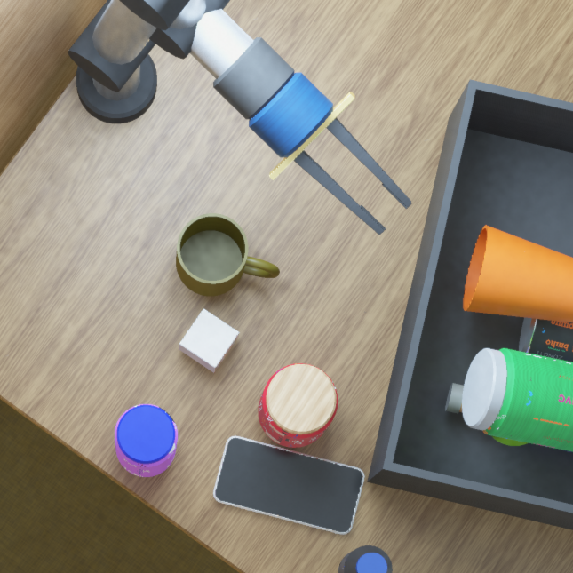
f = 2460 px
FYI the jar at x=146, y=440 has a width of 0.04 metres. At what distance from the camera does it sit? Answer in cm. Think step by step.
Real span ~ 4.0 cm, as given
Edge pixels: (115, 440), (177, 440)
Apparent span = 177 - 115 = 62 px
Distance = focal length * real span / apparent span = 2460 * 4.0 / 62 = 158.7 cm
